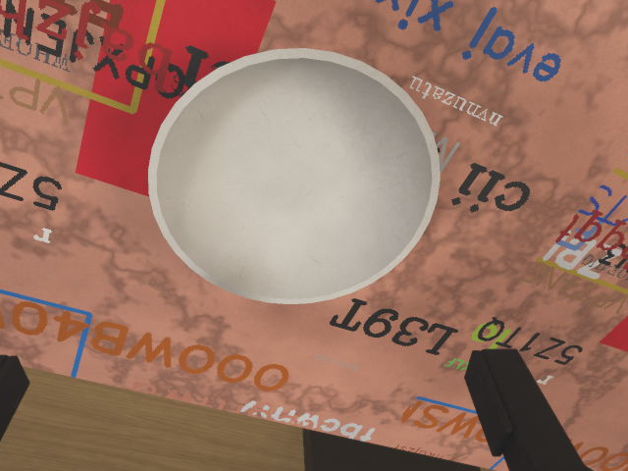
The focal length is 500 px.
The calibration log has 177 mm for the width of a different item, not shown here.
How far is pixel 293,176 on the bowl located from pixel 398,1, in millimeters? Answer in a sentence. Between pixel 293,176 on the bowl and pixel 398,1, the distance is 77 mm.
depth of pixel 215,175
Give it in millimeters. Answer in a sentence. Relative to the camera, pixel 215,175 sits at a depth of 204 mm.
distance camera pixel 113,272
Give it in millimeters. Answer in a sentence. Seen from the camera, pixel 113,272 lies at a depth of 237 mm.
